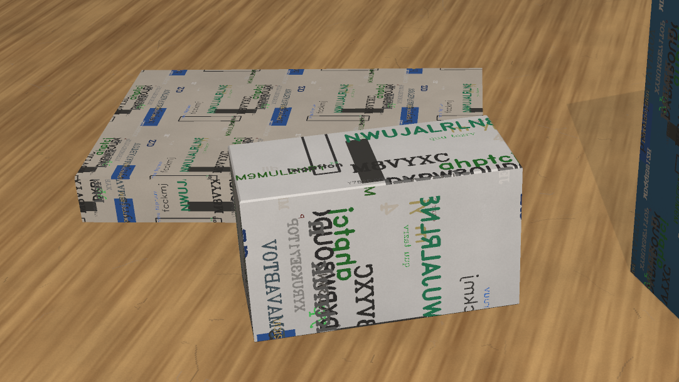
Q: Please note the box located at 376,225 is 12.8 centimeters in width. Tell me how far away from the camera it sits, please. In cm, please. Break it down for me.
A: Physical size ≈ 12.8 cm (given)
Edge pixels: (238, 244), (521, 210)
Size in pixels = √((521 - 238)² + (244 - 210)²) = 285 px
Focal length ≈ 1190 px
Depth = focal length × physical size / size in pixels = 1190 × 12.8 / 285 = 53.4 cm
